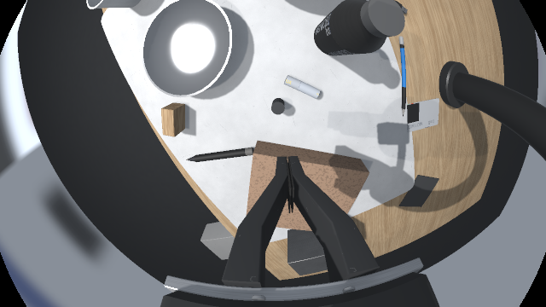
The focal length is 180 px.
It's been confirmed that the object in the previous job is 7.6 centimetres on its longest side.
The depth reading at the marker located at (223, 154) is 28.9 centimetres.
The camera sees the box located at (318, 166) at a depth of 25.3 centimetres.
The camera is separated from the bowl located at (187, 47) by 21.5 centimetres.
